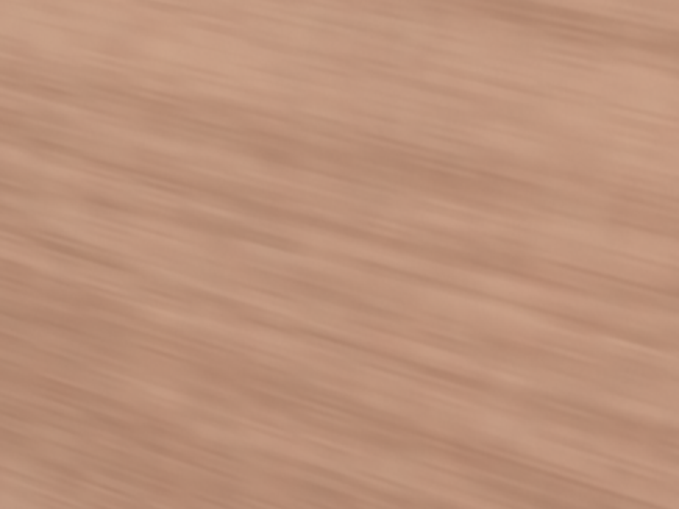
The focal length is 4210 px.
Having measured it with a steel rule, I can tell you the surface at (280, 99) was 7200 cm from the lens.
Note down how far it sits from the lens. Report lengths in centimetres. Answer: That 7200 cm doesn't fit this picture. I'd estimate 83.5 cm.
